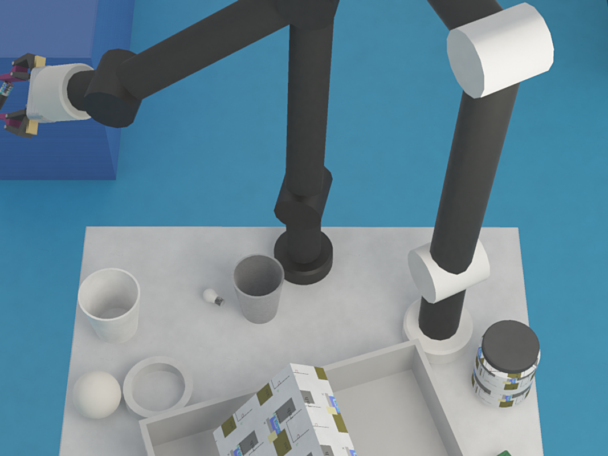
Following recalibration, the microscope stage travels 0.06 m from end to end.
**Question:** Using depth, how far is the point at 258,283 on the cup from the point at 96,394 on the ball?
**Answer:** Around 0.3 m, point to point.

